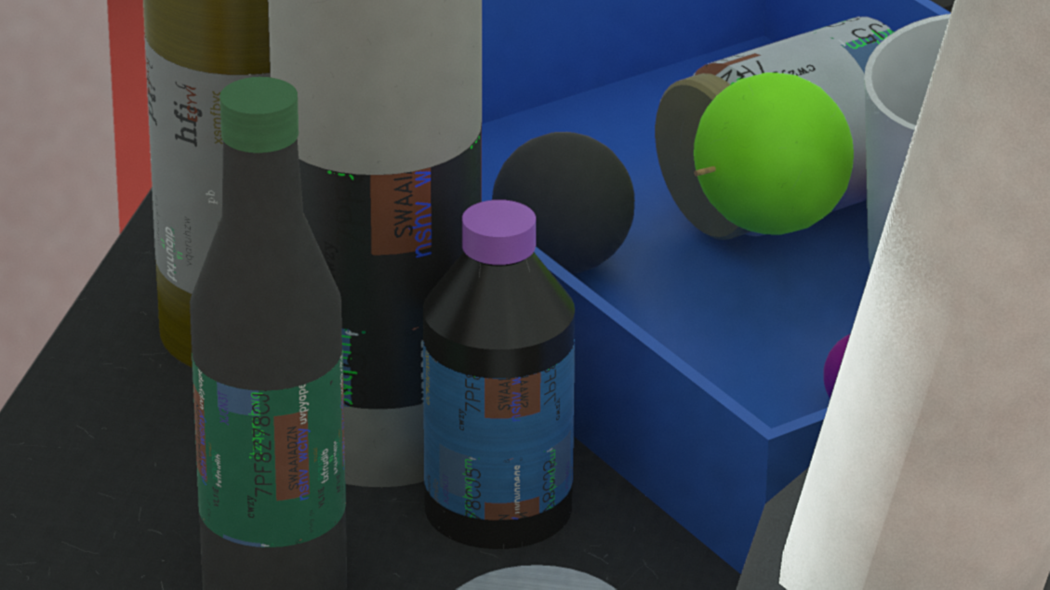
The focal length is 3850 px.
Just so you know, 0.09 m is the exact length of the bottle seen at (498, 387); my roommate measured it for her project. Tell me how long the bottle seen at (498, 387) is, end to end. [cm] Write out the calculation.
Real size: about 9.0 cm, as given
Answer: 9.0 cm
